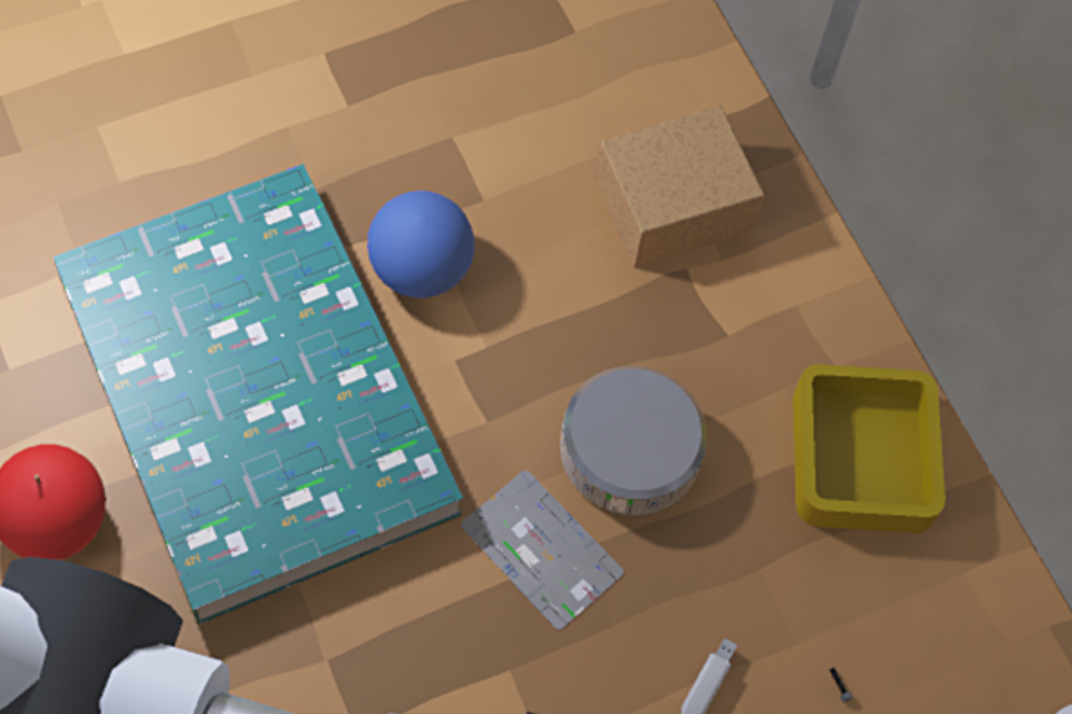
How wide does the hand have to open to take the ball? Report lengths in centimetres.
6.4 centimeters.
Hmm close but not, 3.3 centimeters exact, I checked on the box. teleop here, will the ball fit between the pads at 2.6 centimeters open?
No.
